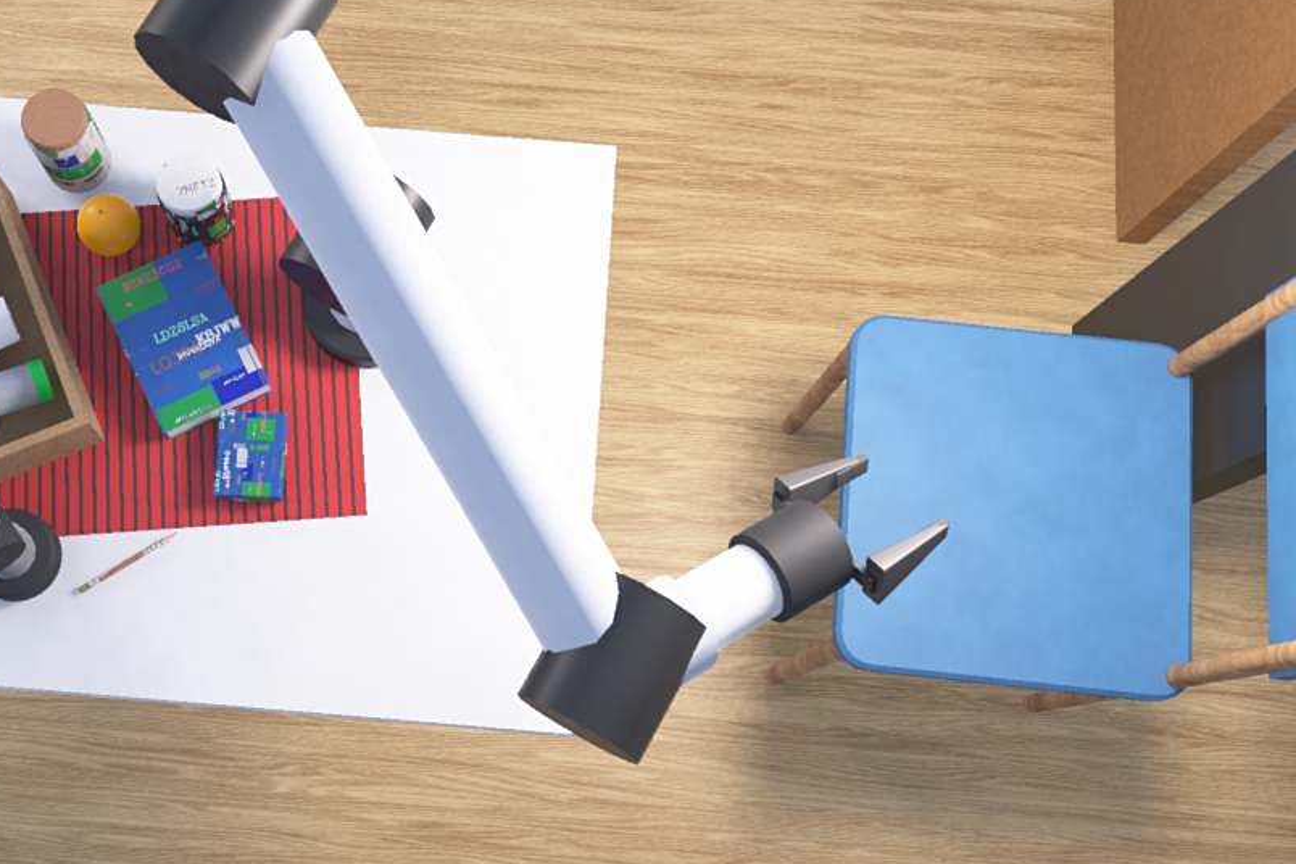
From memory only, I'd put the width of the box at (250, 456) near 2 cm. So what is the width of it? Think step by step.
Depth ≈ 156.9 cm
Edge pixels: (218, 453), (284, 458)
Apparent size = √((284 - 218)² + (458 - 453)²) = 66 px
Focal length ≈ 1520 px
Physical size = depth · apparent size / focal length = 156.9 · 66 / 1520 = 6.8 cm
